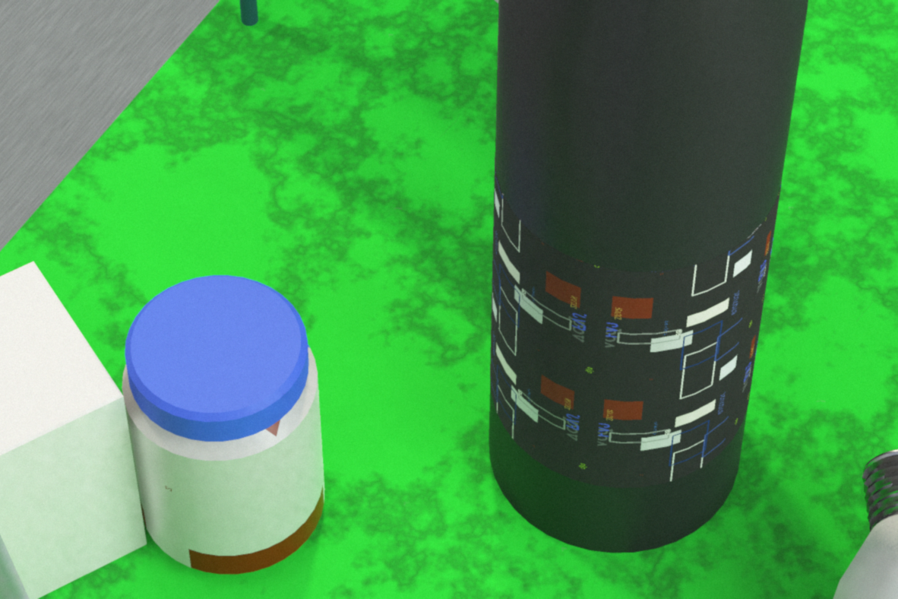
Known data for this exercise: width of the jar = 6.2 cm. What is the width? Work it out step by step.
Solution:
Actual size ≈ 6.2 cm, as given
Answer: 6.2 cm
